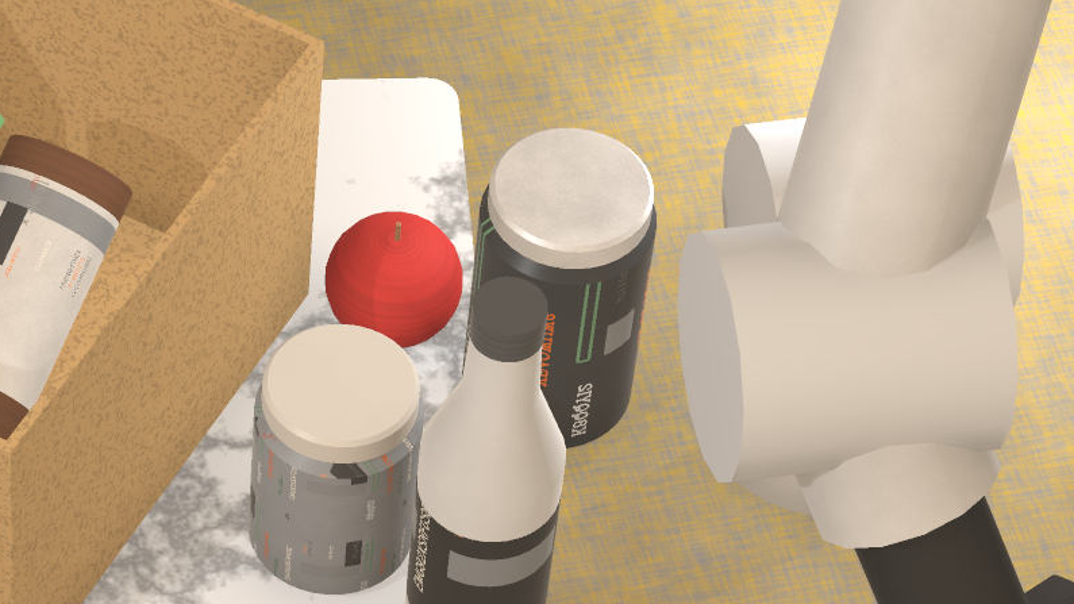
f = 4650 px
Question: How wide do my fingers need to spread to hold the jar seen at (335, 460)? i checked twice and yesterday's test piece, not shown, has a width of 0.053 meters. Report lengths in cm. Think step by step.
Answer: Depth ≈ 197.8 cm
Endpoints: (251, 453), (418, 464)
Span in the image = √((418 - 251)² + (464 - 453)²) = 167 px
Actual span = depth · span in the image / focal length = 197.8 · 167 / 4650 = 7.1 cm
